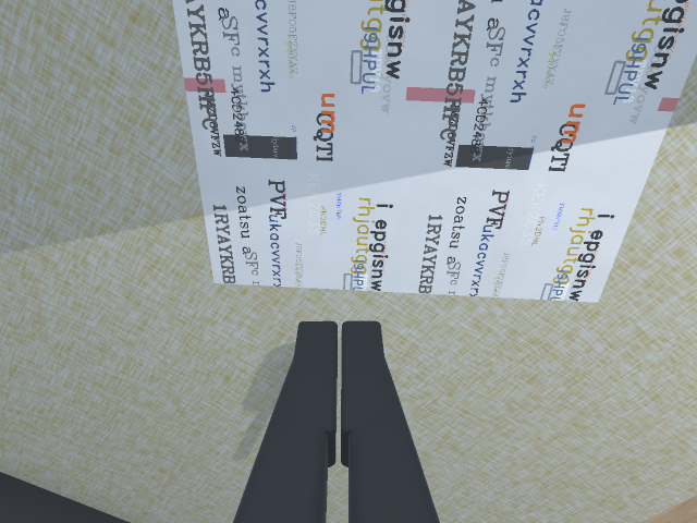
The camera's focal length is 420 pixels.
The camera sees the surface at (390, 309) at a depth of 33.4 cm.
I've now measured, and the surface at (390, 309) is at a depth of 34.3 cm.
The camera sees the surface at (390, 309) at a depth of 34.3 cm.
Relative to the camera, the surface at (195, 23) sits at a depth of 24.7 cm.
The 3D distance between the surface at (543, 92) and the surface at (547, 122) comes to 1.9 cm.
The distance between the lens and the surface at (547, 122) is 26.6 cm.
